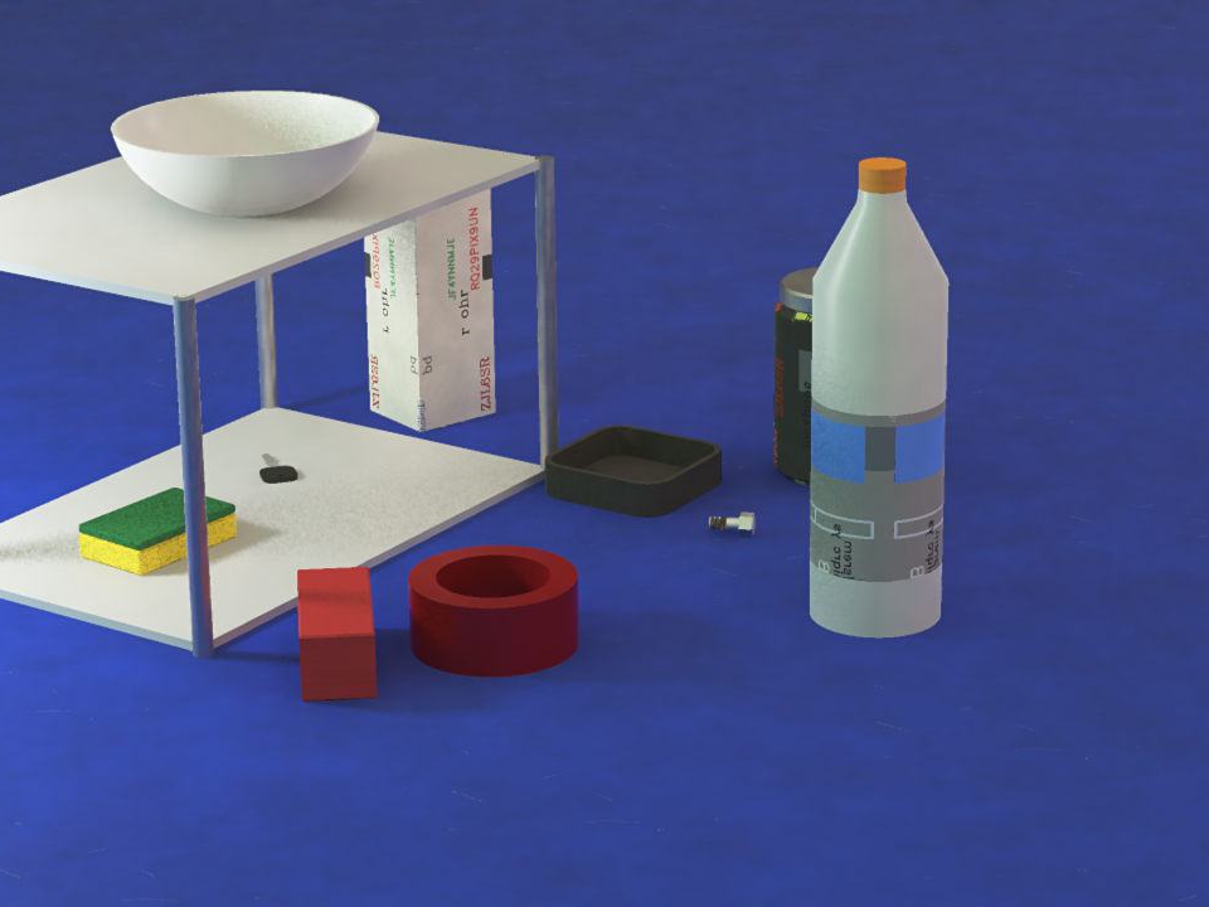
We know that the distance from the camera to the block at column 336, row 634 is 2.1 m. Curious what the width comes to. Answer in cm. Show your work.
Distance from the camera ≈ 210.0 cm (given)
Opposite edges: (298, 635), (373, 632)
Apparent size = √((373 − 298)² + (635 − 632)²) = 75 px
Focal length ≈ 3390 px
Actual size = distance from the camera × apparent size / focal length = 210.0 × 75 / 3390 = 4.6 cm
